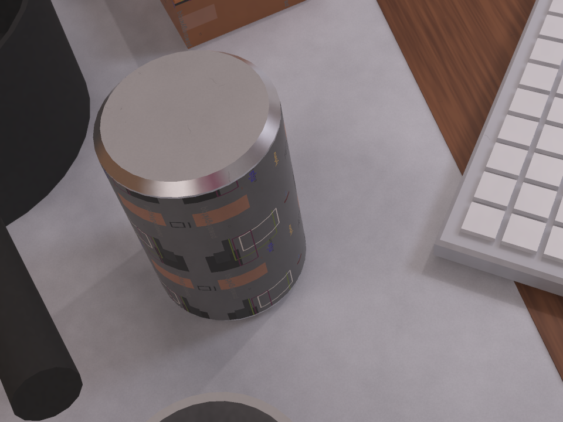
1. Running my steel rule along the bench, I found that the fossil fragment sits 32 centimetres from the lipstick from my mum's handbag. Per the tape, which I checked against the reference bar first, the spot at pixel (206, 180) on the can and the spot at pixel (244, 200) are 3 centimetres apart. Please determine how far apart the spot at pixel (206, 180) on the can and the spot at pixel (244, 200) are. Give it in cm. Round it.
3
